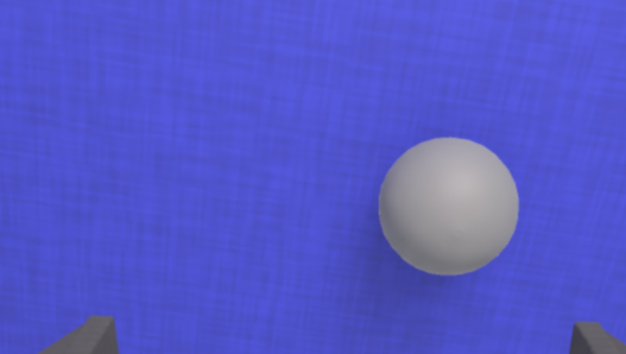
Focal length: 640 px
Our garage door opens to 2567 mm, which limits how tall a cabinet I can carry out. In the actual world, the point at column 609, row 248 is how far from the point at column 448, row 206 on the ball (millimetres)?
about 110 mm

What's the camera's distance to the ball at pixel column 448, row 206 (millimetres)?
about 235 mm

